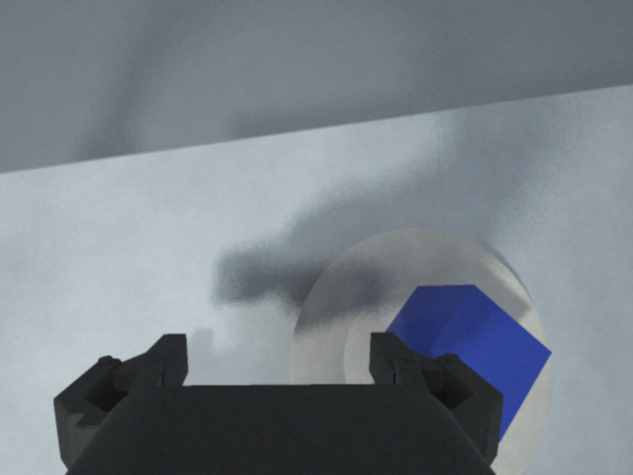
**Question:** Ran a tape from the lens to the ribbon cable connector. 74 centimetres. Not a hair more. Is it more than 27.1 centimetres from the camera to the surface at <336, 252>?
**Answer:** No.

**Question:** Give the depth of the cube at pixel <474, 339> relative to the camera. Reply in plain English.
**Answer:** Its depth is about 17.1 centimetres.

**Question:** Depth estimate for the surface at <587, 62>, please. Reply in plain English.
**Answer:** Around 150.9 centimetres.

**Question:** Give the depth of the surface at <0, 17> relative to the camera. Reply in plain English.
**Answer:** 95.8 centimetres, roughly.

